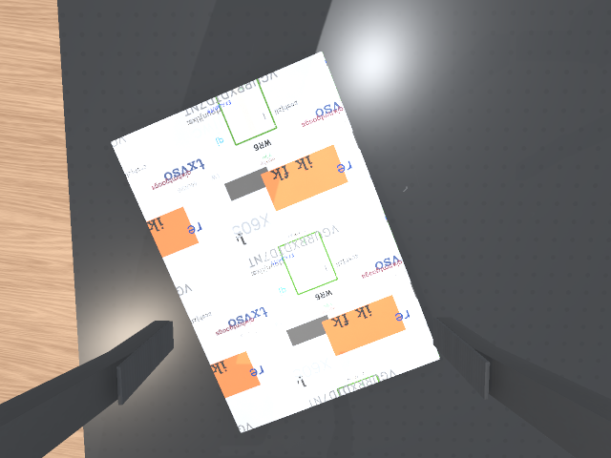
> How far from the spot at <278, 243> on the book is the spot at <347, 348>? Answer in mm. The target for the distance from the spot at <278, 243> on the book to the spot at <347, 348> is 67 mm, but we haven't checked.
roughly 97 mm
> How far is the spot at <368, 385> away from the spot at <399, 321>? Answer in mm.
roughly 57 mm
